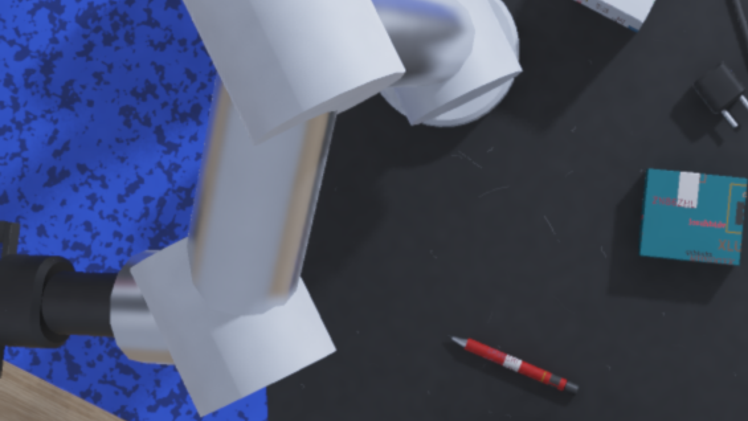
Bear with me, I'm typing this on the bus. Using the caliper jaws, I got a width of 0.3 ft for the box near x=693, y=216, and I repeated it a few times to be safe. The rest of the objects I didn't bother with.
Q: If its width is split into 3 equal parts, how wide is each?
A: 0.1 ft.
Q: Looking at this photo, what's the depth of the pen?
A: ~5.6 ft.
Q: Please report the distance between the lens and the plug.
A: ~5.6 ft.
